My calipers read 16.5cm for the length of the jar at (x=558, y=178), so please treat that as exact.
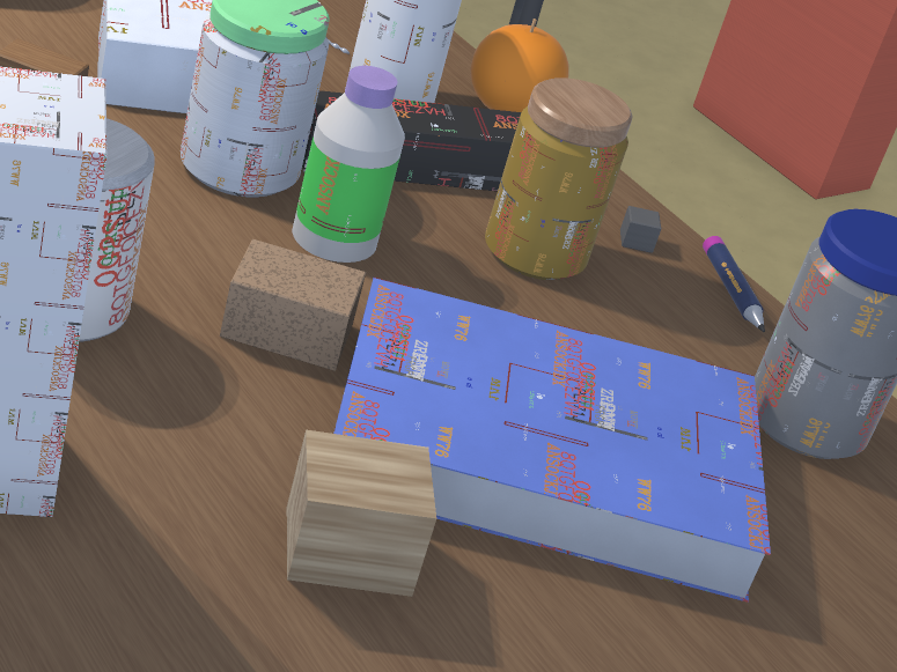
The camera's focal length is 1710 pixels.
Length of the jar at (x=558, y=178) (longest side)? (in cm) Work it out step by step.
True size ≈ 16.5 cm, as given
There's nothing to calculate: the length is 16.5 cm.
